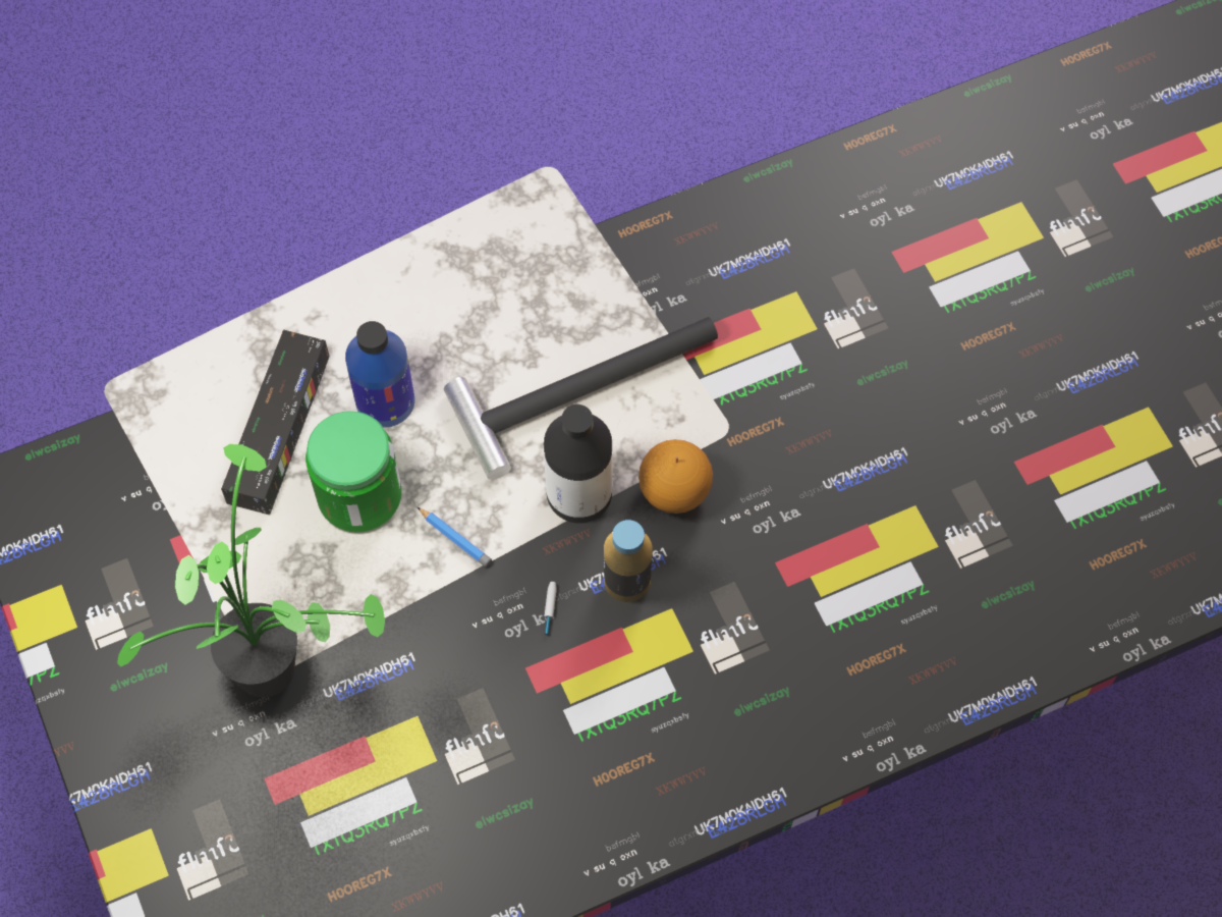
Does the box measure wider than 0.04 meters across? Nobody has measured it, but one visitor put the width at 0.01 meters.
Yes
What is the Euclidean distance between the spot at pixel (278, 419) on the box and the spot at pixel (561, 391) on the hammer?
About 0.29 meters
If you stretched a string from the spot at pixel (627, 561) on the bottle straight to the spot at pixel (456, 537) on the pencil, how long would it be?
About 0.2 meters
